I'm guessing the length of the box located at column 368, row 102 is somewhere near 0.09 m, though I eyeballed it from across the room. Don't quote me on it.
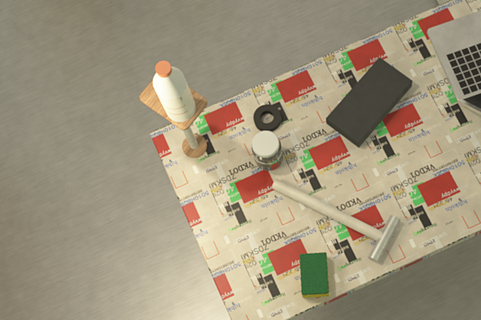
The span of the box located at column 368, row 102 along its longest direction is 0.21 m.
